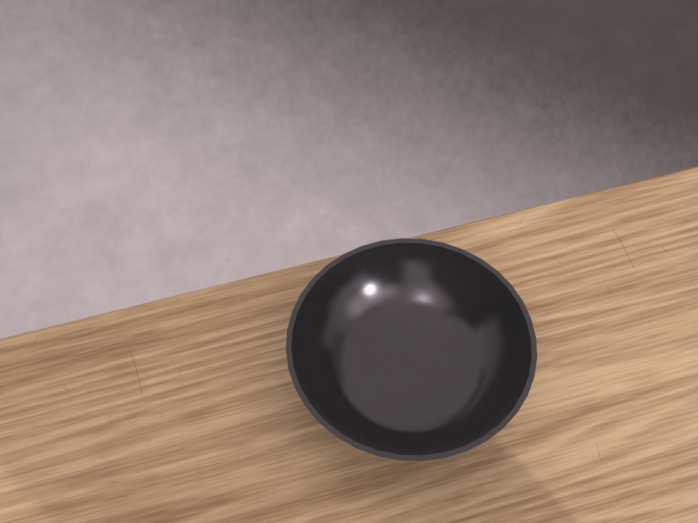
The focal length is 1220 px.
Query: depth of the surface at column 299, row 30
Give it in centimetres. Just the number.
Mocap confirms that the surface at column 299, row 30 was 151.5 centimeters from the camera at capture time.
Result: 151.5
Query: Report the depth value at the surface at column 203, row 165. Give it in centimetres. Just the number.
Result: 140.5
